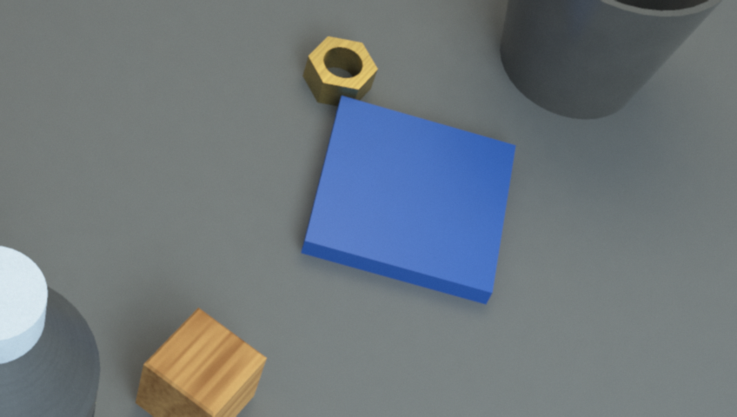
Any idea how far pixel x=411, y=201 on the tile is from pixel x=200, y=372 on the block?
13 centimeters.
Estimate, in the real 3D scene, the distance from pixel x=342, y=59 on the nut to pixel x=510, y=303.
12.9 centimeters.
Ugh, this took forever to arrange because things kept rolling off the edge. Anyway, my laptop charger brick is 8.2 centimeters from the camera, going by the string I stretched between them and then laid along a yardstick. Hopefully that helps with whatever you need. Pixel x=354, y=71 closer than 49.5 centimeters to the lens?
No.
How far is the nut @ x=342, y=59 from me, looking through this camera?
67 centimeters.
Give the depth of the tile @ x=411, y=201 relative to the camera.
63.2 centimeters.
